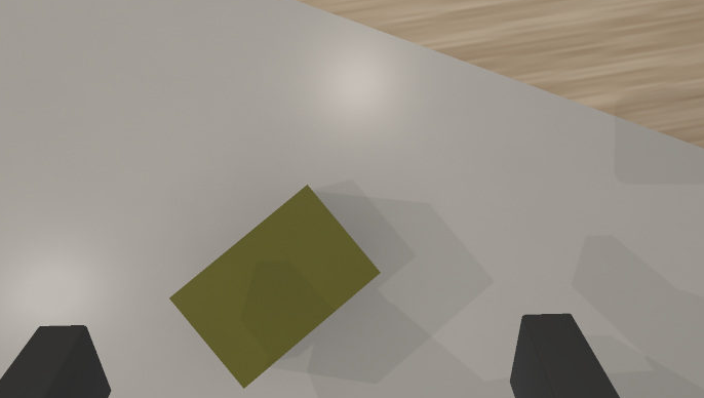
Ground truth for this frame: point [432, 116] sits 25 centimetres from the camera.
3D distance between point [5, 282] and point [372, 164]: 17.1 centimetres
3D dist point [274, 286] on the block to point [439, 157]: 9.8 centimetres
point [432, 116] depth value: 25 centimetres
